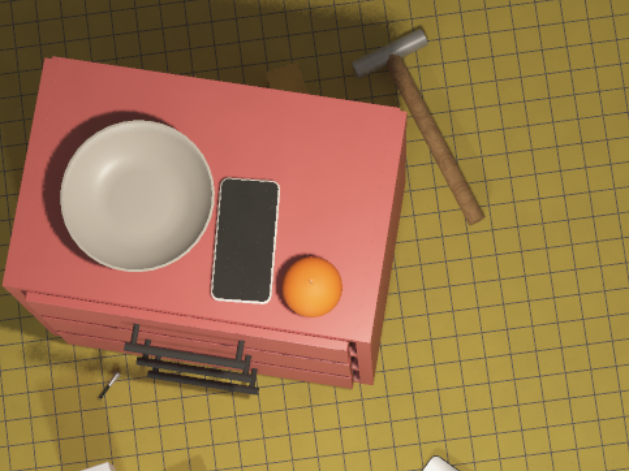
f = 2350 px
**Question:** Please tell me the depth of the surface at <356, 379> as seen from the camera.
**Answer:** ~325 cm

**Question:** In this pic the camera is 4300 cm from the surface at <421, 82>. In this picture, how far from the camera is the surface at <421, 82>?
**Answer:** It looks closer to 334 cm, so I'd double-check that 4300 cm.

